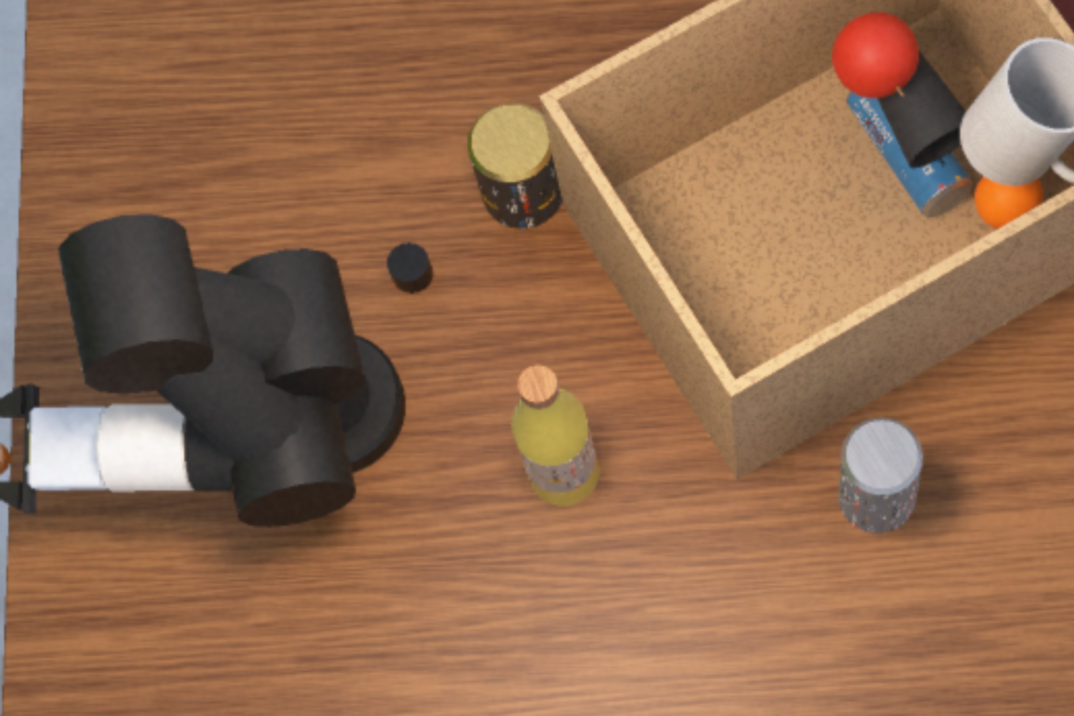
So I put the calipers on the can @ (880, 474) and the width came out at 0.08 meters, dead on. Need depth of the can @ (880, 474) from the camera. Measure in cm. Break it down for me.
Real span = 8.0 cm (given)
Opposite edges: (841, 469), (918, 481)
Span in the image = √((918 − 841)² + (481 − 469)²) = 78 px
Focal length ≈ 2420 px
Depth = focal length × real span / span in the image = 2420 × 8.0 / 78 = 248.2 cm
